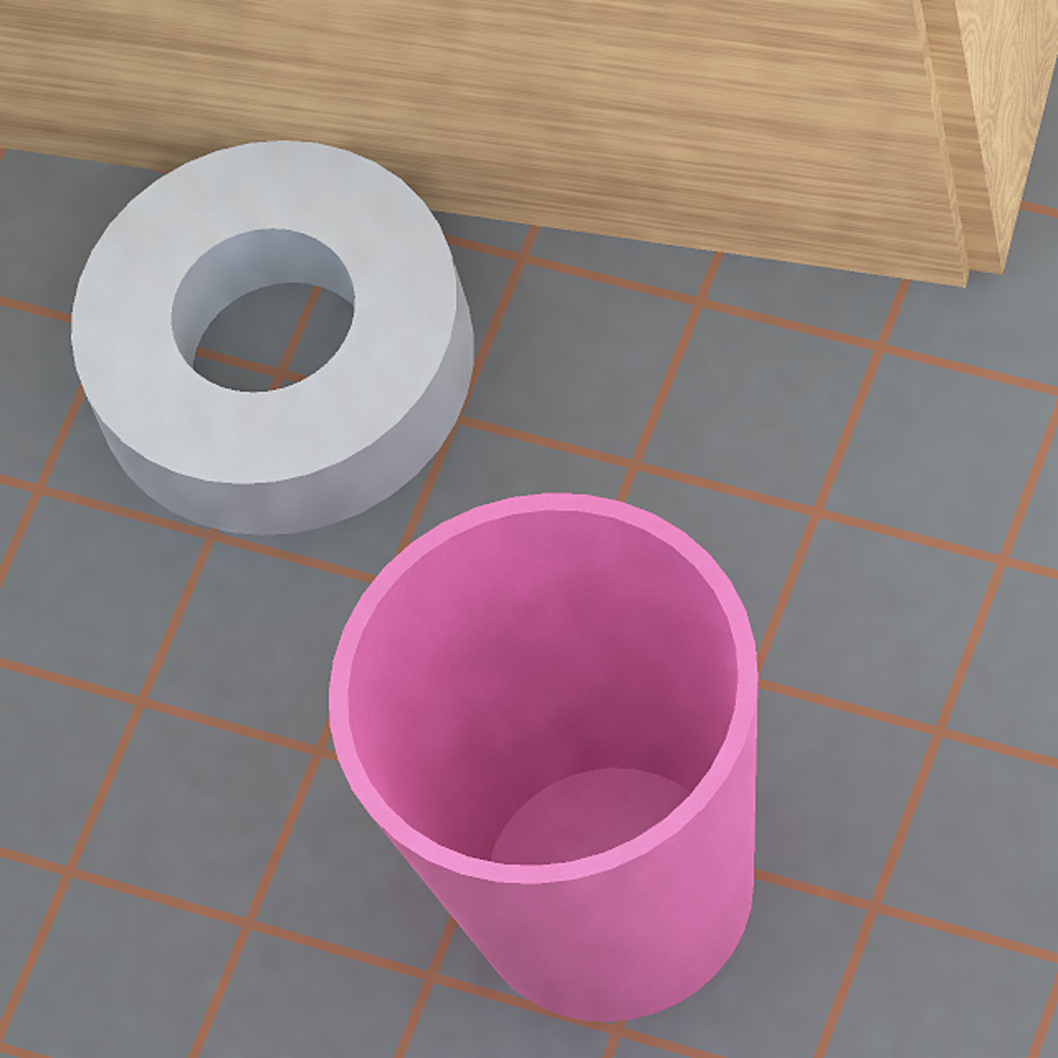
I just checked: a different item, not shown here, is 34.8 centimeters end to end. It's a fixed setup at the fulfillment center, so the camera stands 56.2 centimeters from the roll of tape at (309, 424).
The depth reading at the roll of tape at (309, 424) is 56.2 centimeters.
